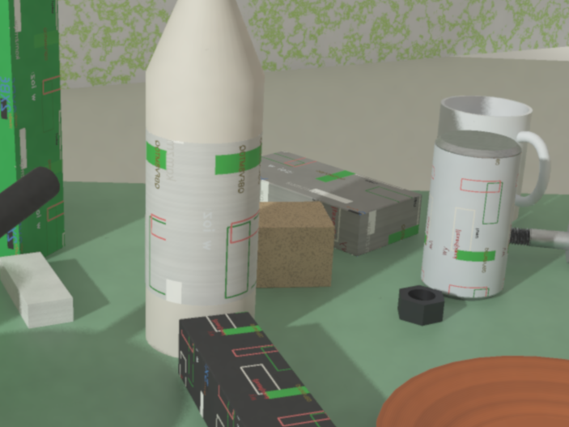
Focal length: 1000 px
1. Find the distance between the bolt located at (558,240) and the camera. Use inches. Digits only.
33.8
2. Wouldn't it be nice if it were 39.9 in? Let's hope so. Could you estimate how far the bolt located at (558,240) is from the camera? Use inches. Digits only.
33.8
